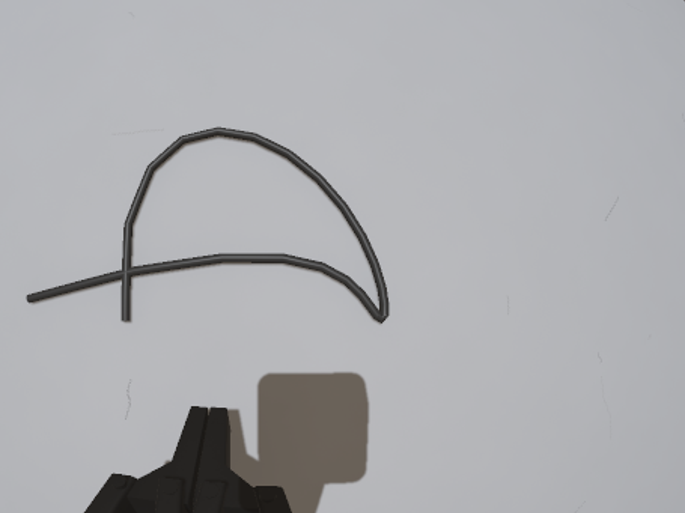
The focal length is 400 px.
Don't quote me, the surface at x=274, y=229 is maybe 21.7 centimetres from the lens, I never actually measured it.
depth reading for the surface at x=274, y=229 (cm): 15.2
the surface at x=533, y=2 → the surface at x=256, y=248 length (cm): 23.9
